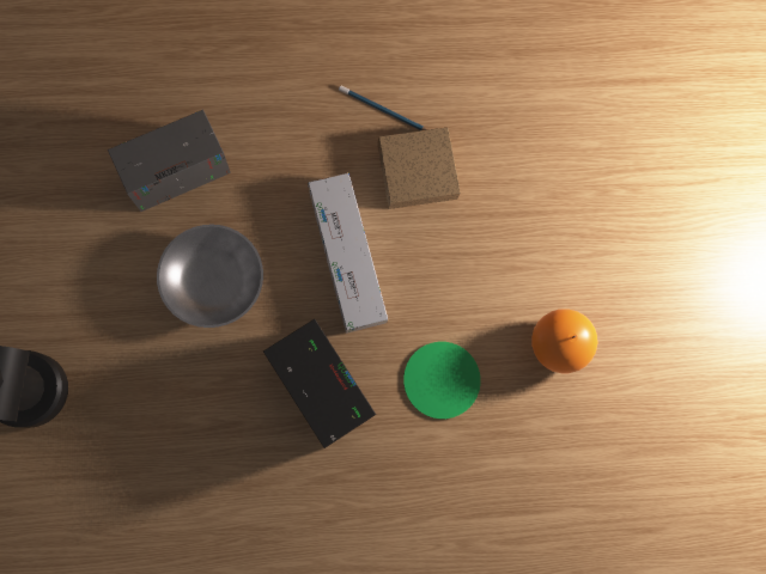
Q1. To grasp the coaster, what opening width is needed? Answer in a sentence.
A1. That'd be about 9.4 centimeters.

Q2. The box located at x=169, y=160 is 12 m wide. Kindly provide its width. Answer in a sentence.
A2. It looks closer to 11.9 centimeters, so I'd double-check that 12 m.

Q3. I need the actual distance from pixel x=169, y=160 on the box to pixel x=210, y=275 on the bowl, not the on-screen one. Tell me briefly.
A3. About 14.8 centimeters apart.

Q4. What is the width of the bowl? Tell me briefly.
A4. Looks like 12.5 centimeters.

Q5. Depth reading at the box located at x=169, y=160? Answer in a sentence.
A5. The camera is 101 centimeters from the box located at x=169, y=160.

